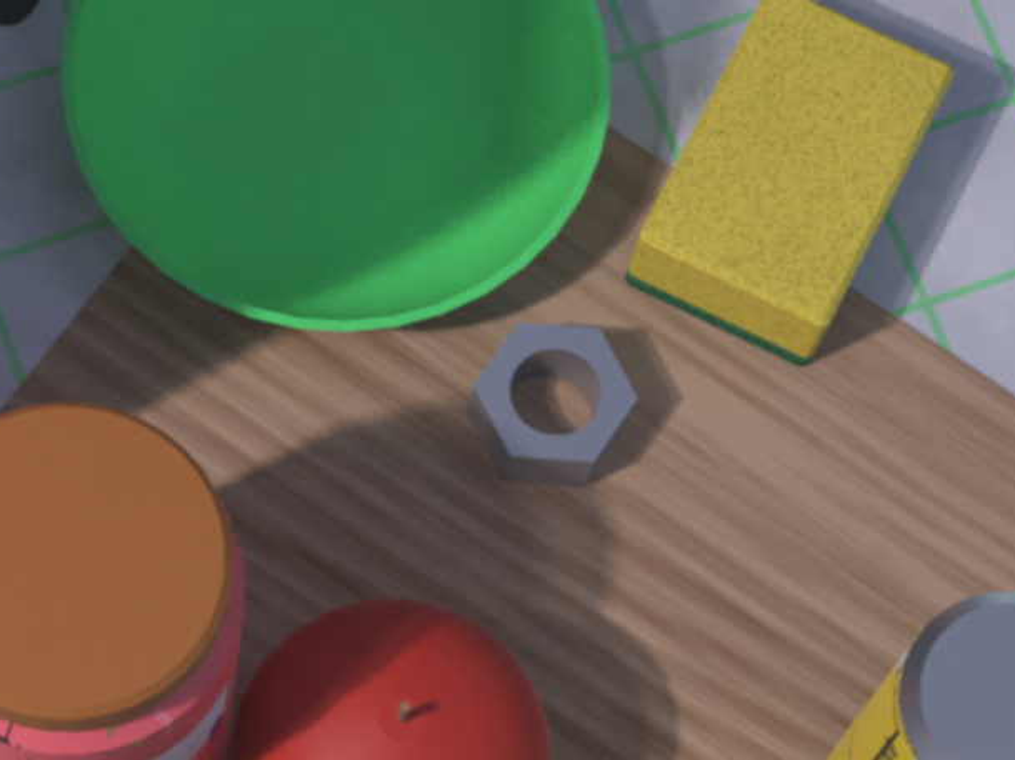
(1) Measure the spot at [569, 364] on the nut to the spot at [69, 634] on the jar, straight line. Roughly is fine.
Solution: Around 22 centimetres.
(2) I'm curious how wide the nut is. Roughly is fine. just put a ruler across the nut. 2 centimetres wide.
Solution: It's 2 centimetres, as stated.
